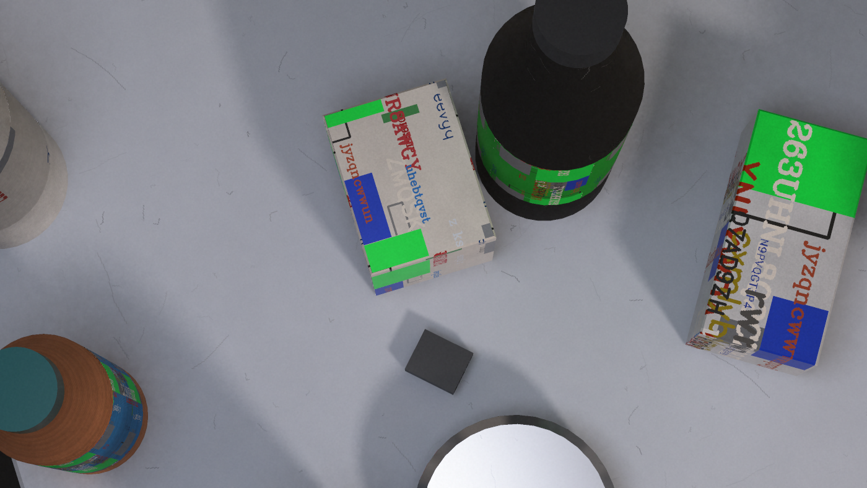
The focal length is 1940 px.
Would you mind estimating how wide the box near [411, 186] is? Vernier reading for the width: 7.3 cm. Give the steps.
Actual span = 7.3 cm (from the question)
Answer: 7.3 cm
